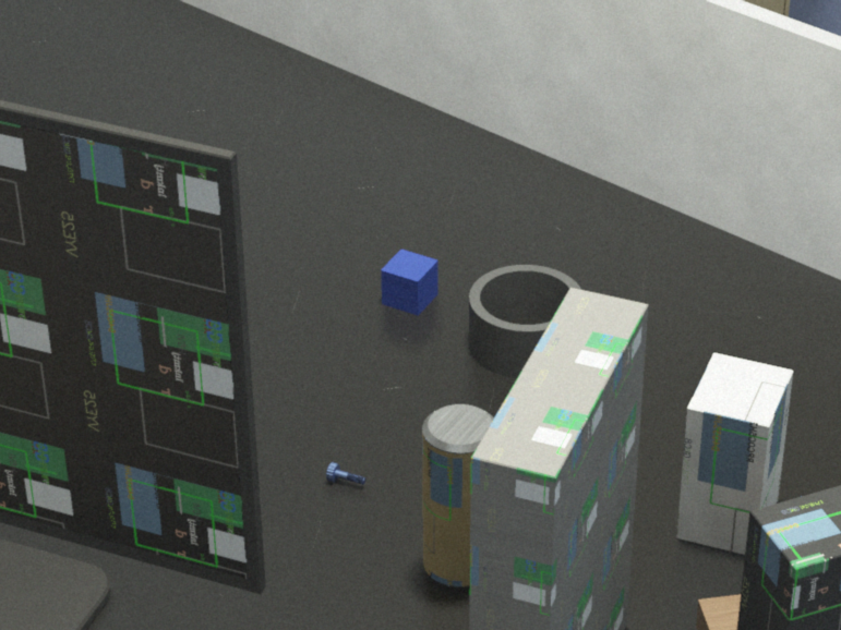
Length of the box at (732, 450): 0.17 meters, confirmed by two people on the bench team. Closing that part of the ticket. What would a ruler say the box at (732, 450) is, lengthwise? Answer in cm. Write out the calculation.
Actual span = 17.0 cm (as stated)
Answer: 17.0 cm
